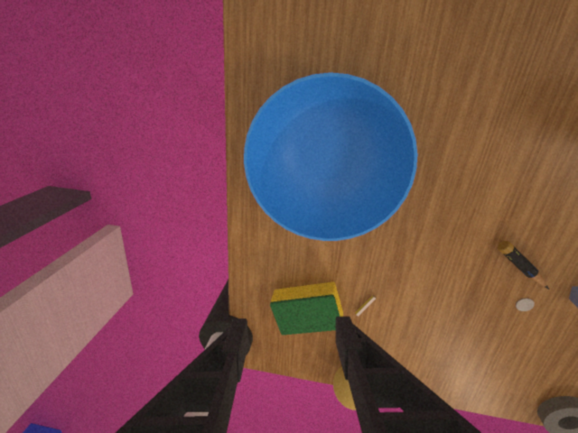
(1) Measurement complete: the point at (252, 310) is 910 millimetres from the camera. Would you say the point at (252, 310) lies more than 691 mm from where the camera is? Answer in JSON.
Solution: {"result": true}
